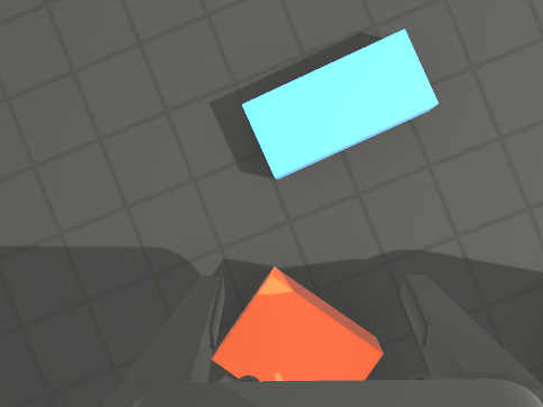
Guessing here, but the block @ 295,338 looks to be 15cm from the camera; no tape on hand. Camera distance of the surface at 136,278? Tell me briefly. Roughly 18.8cm from the viewpoint.
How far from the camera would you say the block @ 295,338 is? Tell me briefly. Maybe 16.3cm.
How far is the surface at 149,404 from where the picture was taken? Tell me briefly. Its depth is about 8.8cm.
